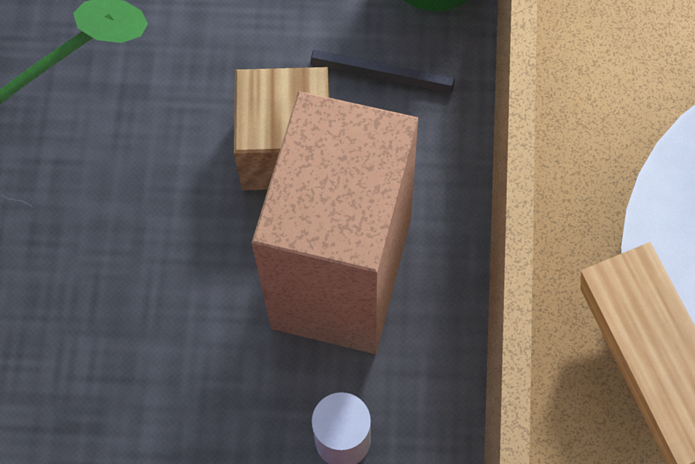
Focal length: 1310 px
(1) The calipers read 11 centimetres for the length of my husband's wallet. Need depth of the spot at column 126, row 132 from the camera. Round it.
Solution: Approx. 59 centimetres.
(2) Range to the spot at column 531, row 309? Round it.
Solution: Approx. 48 centimetres.
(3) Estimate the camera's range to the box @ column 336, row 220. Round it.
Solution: Approx. 46 centimetres.
